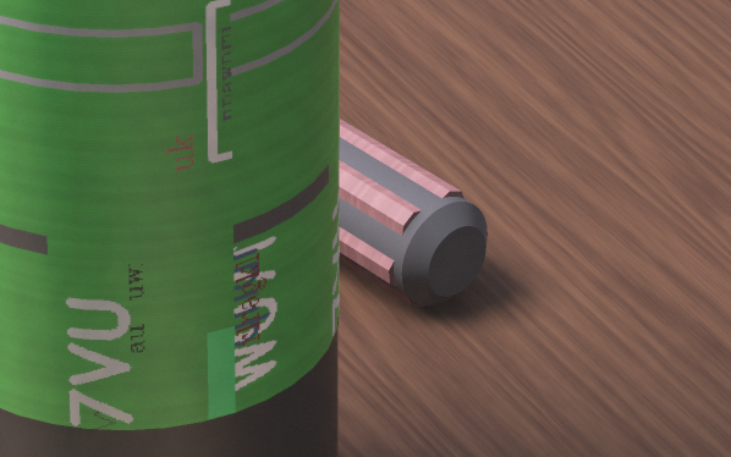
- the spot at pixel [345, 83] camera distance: 74 centimetres
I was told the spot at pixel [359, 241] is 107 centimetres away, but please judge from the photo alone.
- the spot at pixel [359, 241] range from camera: 67 centimetres
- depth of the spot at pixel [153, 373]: 57 centimetres
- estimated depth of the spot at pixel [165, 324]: 57 centimetres
